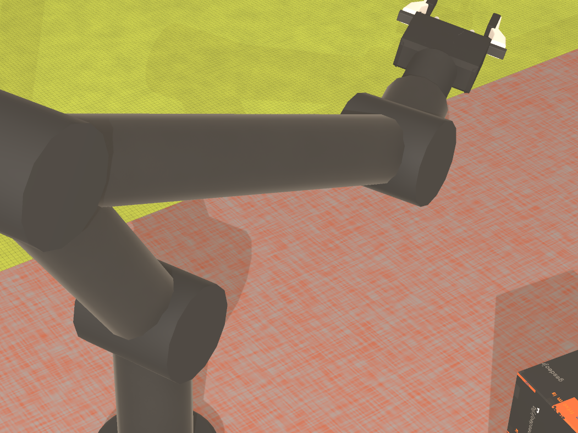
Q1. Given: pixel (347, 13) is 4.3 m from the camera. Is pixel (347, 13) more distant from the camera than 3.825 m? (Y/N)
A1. Y

